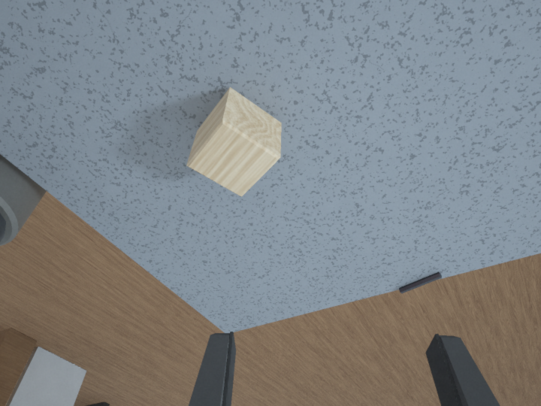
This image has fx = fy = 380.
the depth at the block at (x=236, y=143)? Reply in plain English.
The block at (x=236, y=143) is at a depth of 21.5 cm.
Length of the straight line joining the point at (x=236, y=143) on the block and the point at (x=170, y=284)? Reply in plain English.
From the point at (x=236, y=143) on the block to the point at (x=170, y=284) it is 21.7 cm.
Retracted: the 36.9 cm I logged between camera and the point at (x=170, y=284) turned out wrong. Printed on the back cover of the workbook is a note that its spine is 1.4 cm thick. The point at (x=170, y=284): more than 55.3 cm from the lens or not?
No
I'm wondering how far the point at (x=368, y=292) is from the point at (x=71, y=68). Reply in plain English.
The point at (x=71, y=68) and the point at (x=368, y=292) are 31.2 cm apart.
